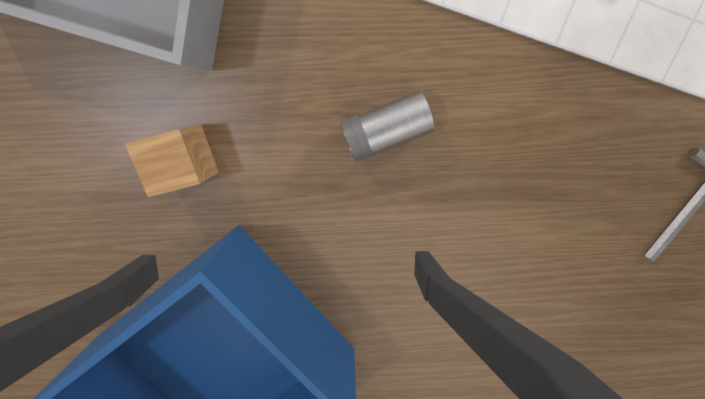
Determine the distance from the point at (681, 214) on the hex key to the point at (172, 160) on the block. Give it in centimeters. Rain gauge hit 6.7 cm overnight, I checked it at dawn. 32.8
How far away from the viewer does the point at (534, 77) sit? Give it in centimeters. 22.3
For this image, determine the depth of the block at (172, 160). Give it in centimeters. 20.1
